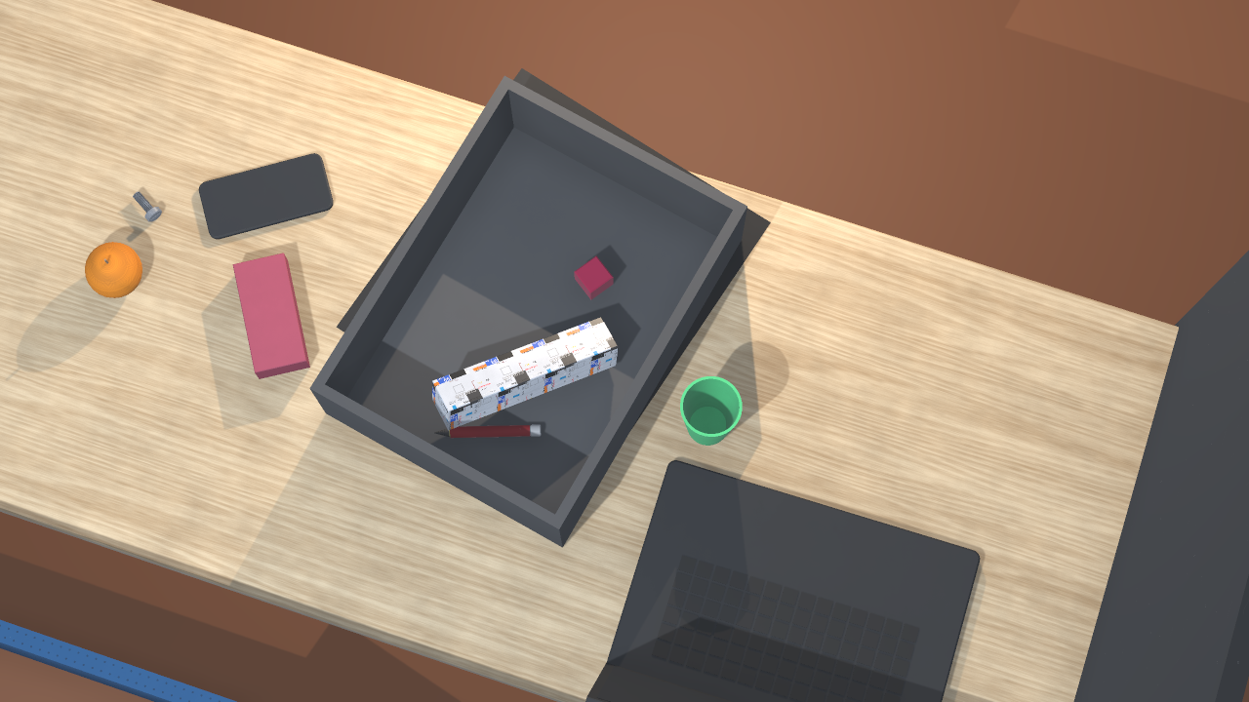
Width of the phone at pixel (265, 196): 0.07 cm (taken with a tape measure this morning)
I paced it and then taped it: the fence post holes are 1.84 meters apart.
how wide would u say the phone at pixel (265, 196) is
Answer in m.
Roughly 0.07 meters. The 0.07 cm figure must have the wrong number or unit.
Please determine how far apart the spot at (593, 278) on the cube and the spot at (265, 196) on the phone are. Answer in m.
I'd say 0.38 meters.
